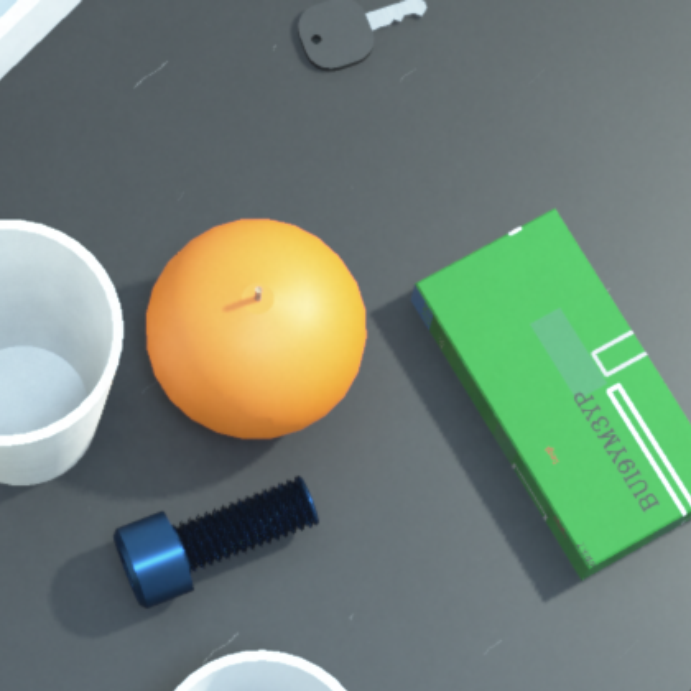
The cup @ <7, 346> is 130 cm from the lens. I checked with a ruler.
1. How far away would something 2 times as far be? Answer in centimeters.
Going by the figure you gave, it's 260 cm.
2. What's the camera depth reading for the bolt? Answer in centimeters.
Depth: 125.5 cm.
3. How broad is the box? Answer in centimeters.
7.7 cm
